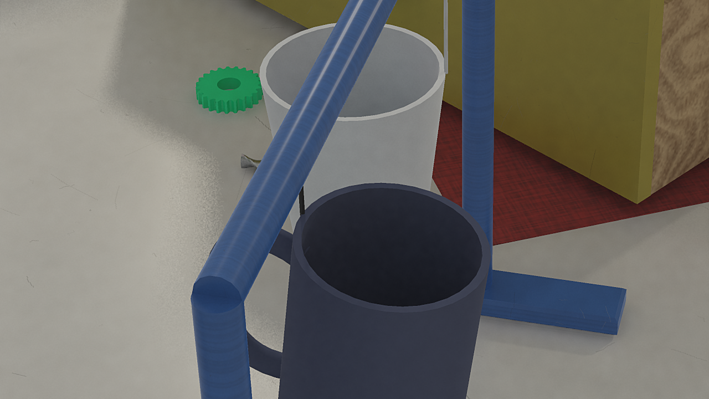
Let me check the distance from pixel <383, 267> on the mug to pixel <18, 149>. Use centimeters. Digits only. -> 52.8
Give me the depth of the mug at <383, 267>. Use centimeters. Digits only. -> 72.6
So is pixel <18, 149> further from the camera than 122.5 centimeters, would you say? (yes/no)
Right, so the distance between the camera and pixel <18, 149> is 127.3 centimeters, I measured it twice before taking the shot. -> Yes
